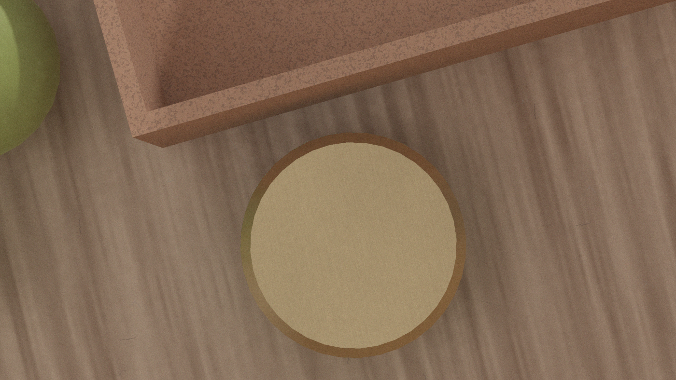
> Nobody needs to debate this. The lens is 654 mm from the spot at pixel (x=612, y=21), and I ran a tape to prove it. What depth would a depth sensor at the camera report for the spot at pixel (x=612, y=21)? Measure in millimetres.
654 mm
